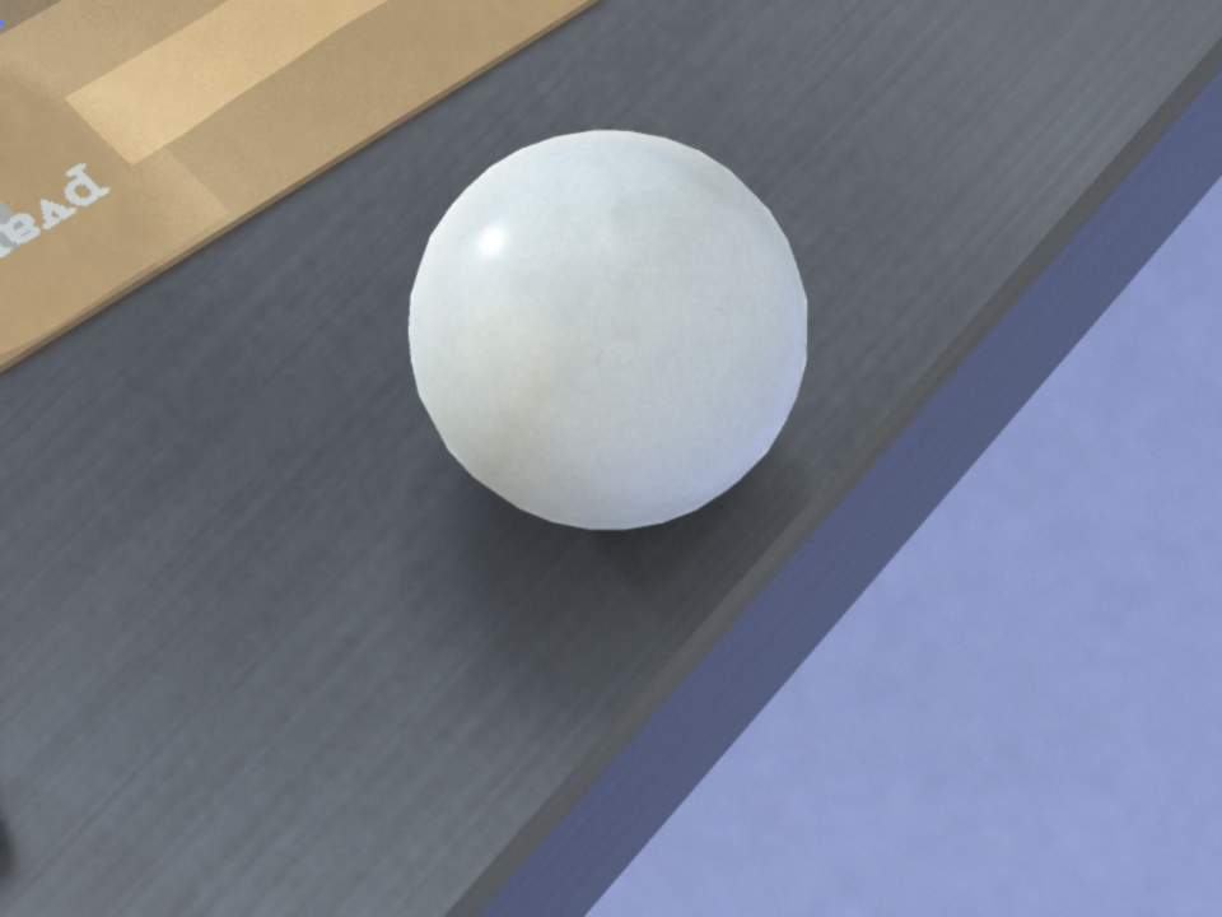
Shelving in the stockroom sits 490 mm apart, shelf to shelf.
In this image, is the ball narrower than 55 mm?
Yes
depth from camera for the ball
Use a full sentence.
In camera coordinates, the ball has a depth of 422 mm.
